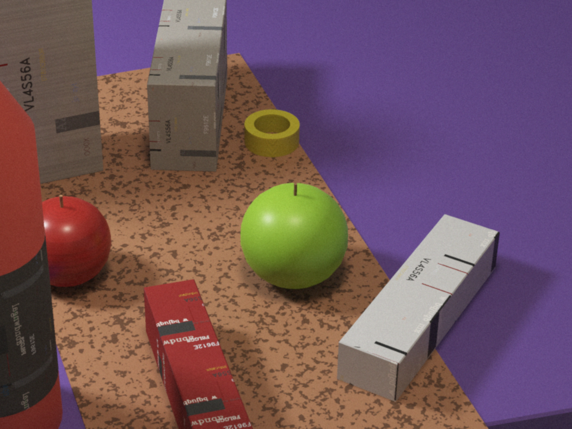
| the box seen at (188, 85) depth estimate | 122 cm |
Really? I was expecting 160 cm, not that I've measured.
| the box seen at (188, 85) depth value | 122 cm |
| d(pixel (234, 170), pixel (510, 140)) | 25 cm |
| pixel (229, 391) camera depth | 98 cm |
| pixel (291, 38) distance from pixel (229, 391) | 57 cm |
